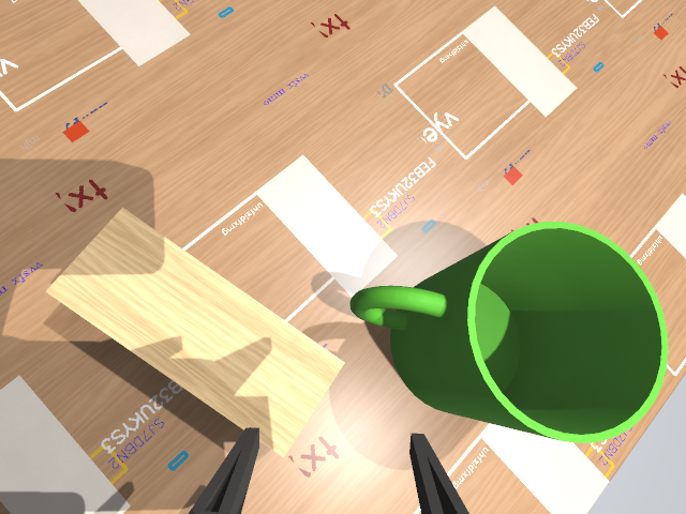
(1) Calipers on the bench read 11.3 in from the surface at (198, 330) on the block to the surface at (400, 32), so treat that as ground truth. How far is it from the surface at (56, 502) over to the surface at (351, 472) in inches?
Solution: 6.7
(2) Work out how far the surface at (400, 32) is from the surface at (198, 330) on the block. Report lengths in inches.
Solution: 11.3
